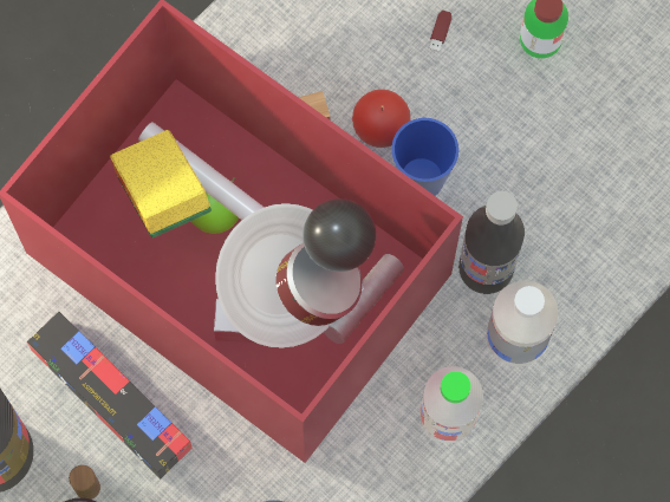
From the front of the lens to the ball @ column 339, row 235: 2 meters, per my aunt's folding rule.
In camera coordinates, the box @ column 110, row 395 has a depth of 2.1 meters.
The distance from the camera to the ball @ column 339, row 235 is 2 meters.
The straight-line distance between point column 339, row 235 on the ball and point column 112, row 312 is 0.3 meters.
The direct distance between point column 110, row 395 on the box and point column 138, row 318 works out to 0.1 meters.
